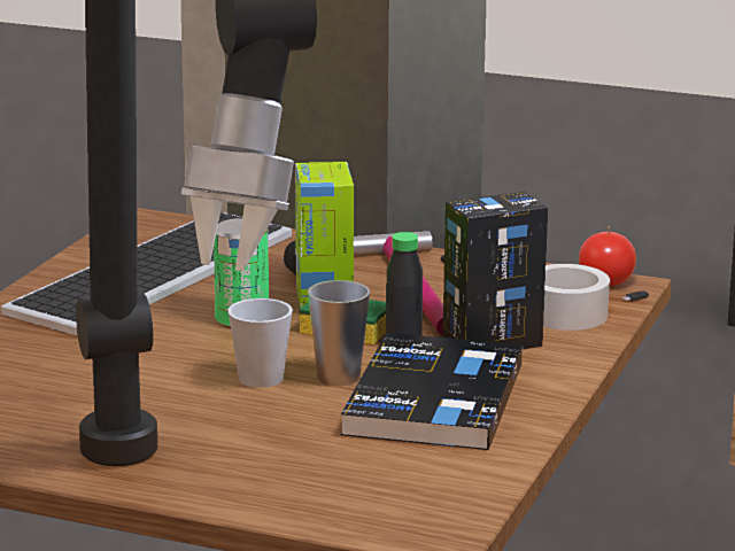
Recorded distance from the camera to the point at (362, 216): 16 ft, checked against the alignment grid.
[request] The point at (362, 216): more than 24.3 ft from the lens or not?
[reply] no
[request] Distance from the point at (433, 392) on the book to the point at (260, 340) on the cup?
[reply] 0.9 ft
